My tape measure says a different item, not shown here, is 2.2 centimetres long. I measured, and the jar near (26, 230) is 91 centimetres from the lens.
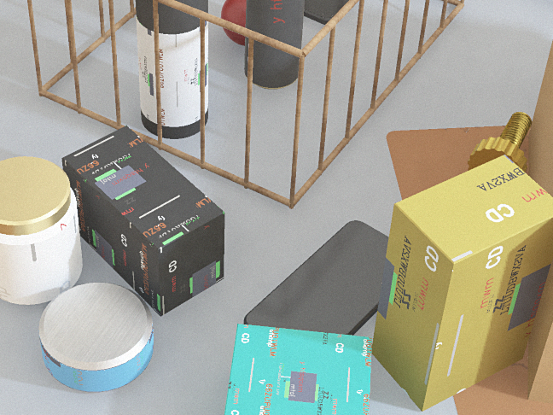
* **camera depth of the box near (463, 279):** 80.5 centimetres
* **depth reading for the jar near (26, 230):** 91 centimetres
